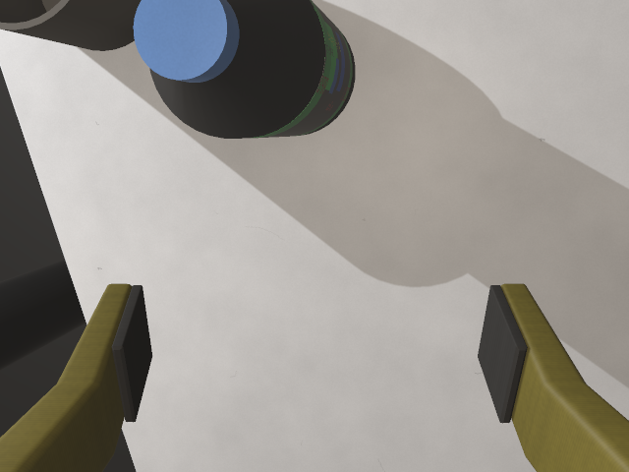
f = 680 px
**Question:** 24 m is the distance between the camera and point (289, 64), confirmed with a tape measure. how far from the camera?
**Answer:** Roughly 24.2 cm. The 24 m figure must have the wrong number or unit.

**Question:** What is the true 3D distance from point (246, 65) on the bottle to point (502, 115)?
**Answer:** 17.9 cm

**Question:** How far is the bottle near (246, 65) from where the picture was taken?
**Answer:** 22.8 cm

